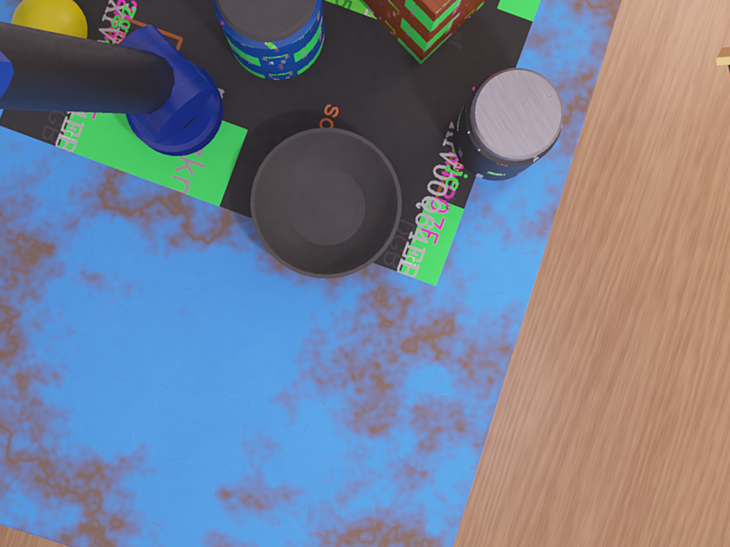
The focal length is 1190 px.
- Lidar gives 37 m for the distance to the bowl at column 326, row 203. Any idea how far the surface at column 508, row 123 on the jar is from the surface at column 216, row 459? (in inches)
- 13.7 inches
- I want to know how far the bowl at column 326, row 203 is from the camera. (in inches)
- 37 m can't be right. It looks like about 36.8 inches.
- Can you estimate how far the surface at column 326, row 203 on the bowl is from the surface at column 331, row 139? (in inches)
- 2.1 inches
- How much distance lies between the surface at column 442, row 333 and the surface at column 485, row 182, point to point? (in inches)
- 4.9 inches
